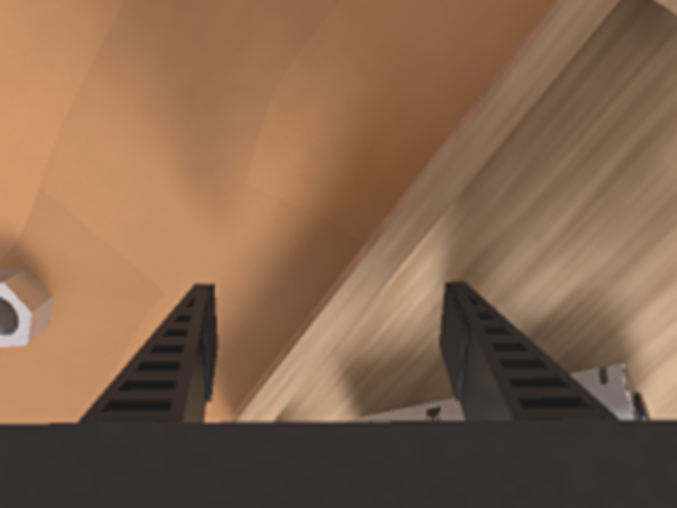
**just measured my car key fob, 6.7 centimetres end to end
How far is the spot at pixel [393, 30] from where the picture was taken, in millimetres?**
150 mm

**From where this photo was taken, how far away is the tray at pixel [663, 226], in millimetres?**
150 mm

